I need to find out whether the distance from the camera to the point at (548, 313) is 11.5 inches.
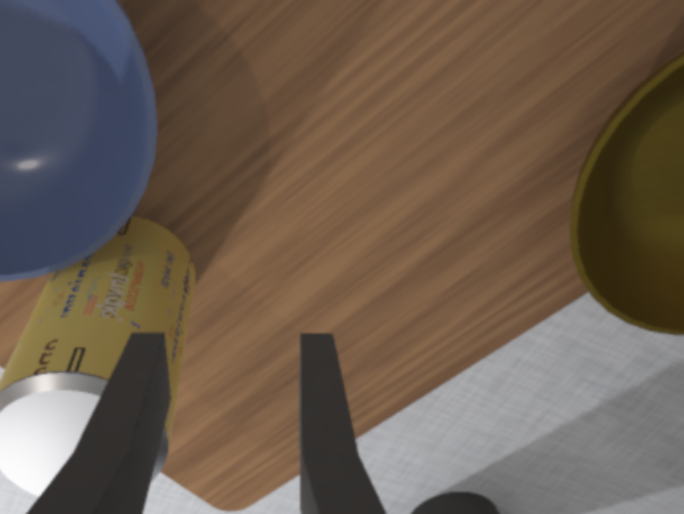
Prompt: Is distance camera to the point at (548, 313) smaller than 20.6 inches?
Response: yes

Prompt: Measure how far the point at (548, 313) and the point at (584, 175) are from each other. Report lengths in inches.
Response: about 4.4 inches

